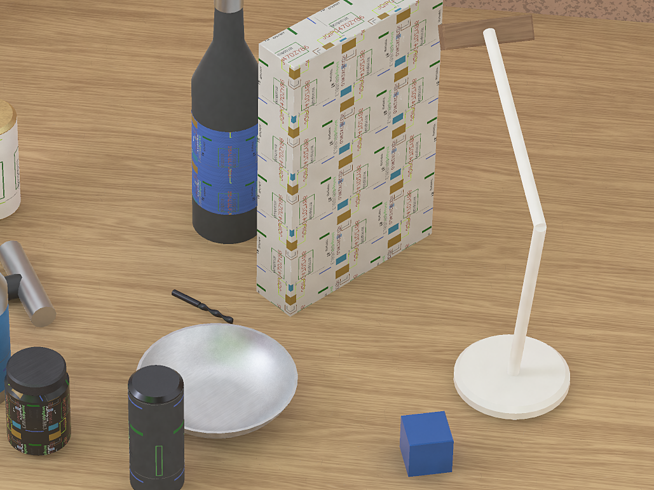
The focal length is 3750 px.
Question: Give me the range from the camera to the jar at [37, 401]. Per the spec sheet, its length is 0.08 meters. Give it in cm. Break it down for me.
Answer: True size = 8.0 cm (from the question)
Edges: (35, 347), (39, 455)
Apparent size = √((39 - 35)² + (455 - 347)²) = 108 px
Depth = focal length · true size / apparent size = 3750 · 8.0 / 108 = 277.8 cm
